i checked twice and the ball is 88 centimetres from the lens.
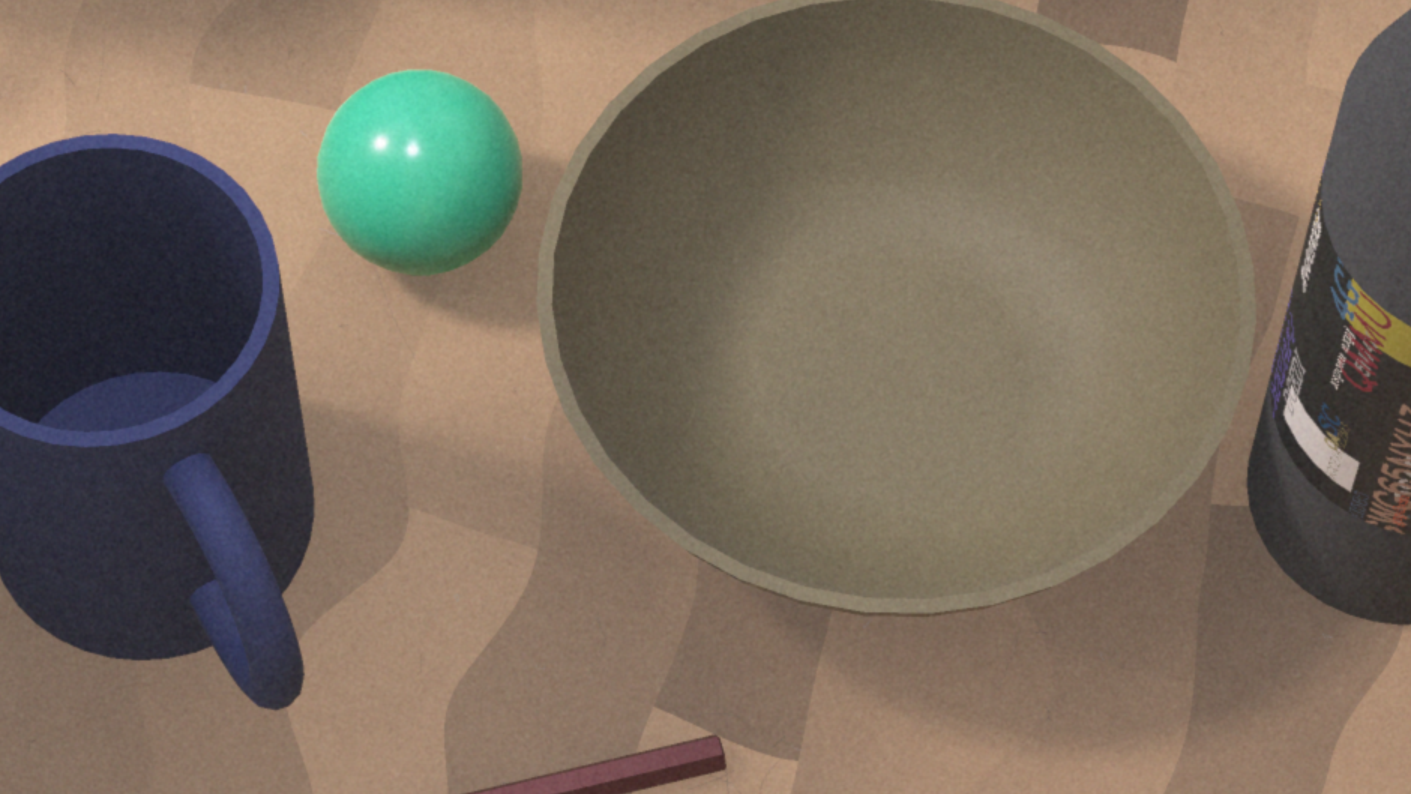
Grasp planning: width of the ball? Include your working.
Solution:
Depth = 88.0 cm (your figure)
Endpoints: (317, 171), (521, 171)
Apparent span = 521 − 317 = 204 px
Focal length ≈ 4370 px
Physical span = depth × apparent span / focal length = 88.0 × 204 / 4370 = 4.1 cm
